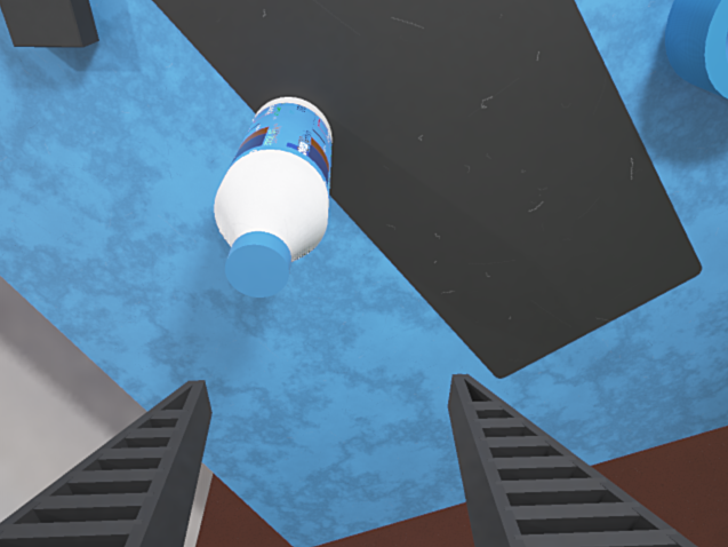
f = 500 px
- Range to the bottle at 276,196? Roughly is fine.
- 26 cm
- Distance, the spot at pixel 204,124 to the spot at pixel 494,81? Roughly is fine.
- 22 cm
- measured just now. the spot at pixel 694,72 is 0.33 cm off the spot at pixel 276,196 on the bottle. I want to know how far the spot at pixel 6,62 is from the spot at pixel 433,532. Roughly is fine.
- 217 cm
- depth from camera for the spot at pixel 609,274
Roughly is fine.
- 48 cm
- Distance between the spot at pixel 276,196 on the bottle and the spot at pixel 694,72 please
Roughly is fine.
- It looks closer to 30 cm, so I'd double-check that 0.33 cm.
